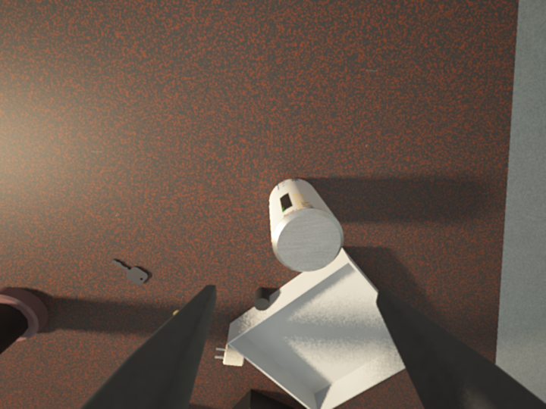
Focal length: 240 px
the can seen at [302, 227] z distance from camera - 210 mm.
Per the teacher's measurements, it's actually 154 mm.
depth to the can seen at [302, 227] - 154 mm.
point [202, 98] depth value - 208 mm.
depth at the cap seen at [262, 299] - 259 mm.
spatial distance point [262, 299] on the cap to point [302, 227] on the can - 141 mm.
